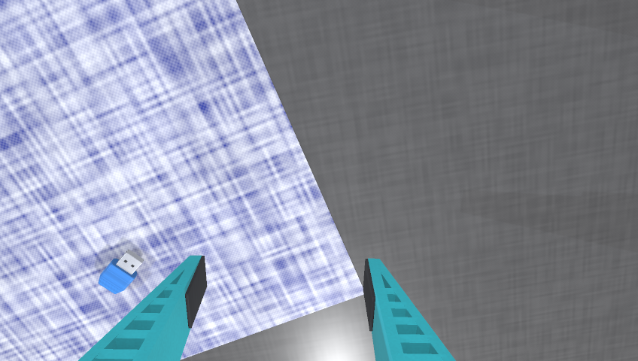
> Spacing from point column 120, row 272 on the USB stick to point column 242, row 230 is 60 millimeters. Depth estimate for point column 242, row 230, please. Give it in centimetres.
roughly 21.1 cm
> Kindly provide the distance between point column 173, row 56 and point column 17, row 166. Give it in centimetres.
roughly 8.6 cm
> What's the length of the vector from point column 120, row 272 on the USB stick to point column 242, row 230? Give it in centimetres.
6 cm
